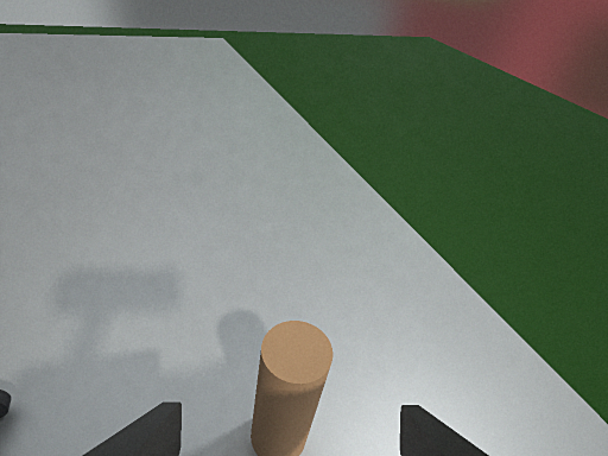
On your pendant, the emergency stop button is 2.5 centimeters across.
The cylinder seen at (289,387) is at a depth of 16 centimeters.
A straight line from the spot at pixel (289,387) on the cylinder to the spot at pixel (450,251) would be 188.7 centimeters long.
